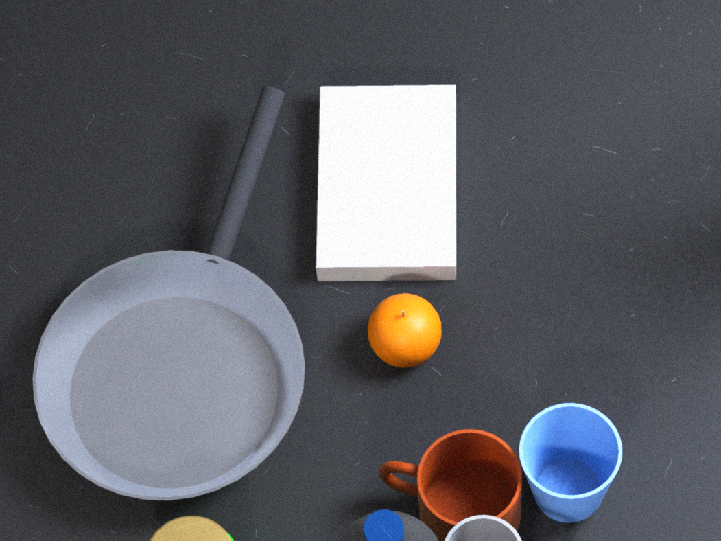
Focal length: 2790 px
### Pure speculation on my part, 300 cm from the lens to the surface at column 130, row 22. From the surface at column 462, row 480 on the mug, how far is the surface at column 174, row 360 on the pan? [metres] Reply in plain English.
The 3D distance between the surface at column 462, row 480 on the mug and the surface at column 174, row 360 on the pan comes to 0.28 meters.

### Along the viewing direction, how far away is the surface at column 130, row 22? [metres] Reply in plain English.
The surface at column 130, row 22 has a depth from the camera of 2.66 meters.

